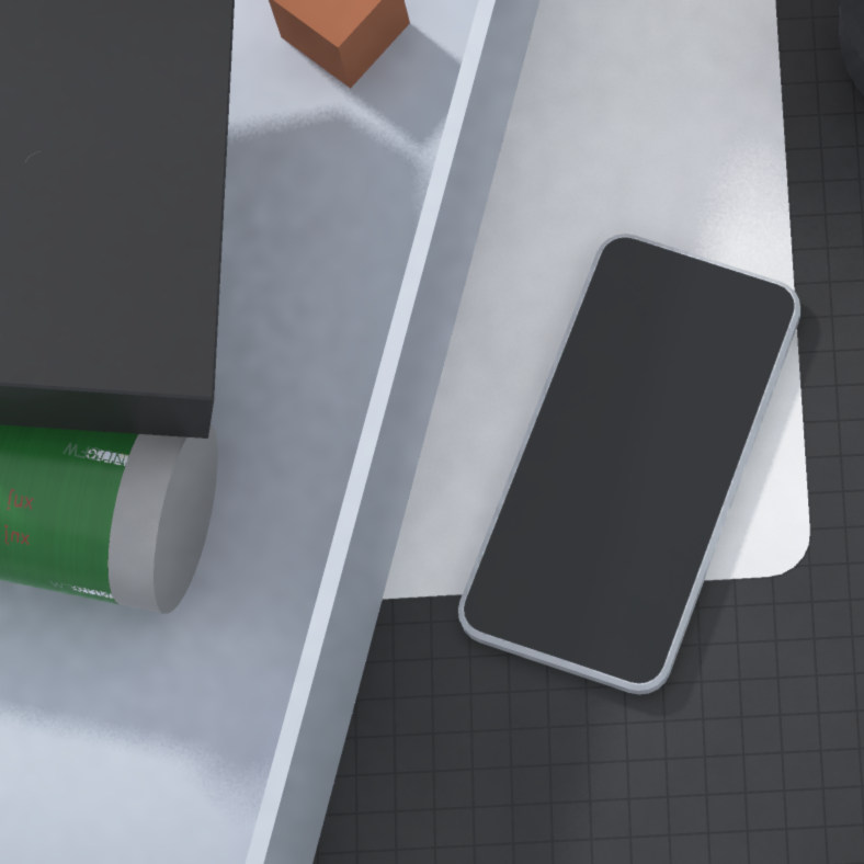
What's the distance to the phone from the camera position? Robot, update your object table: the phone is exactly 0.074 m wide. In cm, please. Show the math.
True span = 7.4 cm (from the question)
Edges: (529, 425), (733, 499)
Span in pixels = √((733 - 529)² + (499 - 425)²) = 217 px
Focal length ≈ 3170 px
Distance = focal length × true span / span in pixels = 3170 × 7.4 / 217 = 108.1 cm
